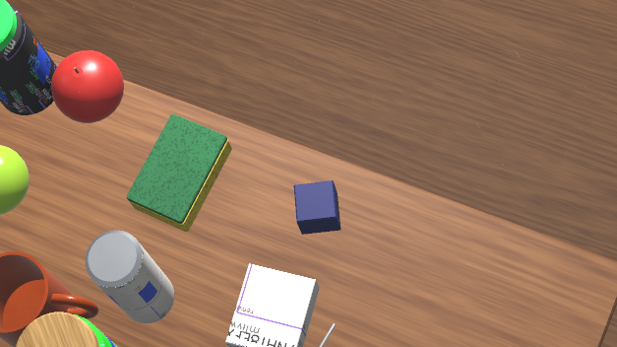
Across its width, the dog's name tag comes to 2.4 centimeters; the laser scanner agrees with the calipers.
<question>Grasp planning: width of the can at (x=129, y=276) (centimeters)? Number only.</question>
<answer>5.1</answer>
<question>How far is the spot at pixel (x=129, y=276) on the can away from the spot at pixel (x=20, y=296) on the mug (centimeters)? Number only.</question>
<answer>19.8</answer>
